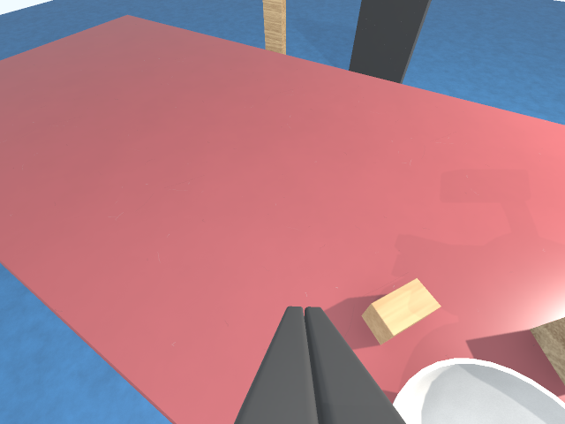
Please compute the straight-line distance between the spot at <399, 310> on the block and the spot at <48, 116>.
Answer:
56.3 centimetres
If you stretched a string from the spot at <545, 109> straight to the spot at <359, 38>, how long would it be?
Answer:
122.2 centimetres
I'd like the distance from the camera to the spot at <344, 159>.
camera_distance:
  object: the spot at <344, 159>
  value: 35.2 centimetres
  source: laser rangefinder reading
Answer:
35.2 centimetres
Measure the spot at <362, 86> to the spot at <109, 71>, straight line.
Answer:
48.3 centimetres
